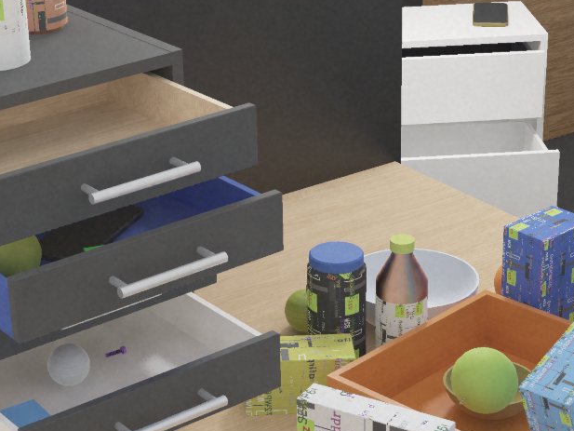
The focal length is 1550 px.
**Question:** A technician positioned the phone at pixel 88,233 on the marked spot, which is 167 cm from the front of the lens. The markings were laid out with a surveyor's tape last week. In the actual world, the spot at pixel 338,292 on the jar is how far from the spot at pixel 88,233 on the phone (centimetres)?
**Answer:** Straight line: 37 cm.

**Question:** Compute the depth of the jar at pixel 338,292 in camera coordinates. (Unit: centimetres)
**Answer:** Depth: 191 cm.

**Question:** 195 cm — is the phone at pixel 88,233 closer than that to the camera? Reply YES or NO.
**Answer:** YES

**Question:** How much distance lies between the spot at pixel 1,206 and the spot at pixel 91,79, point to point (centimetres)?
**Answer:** It comes to 27 cm.

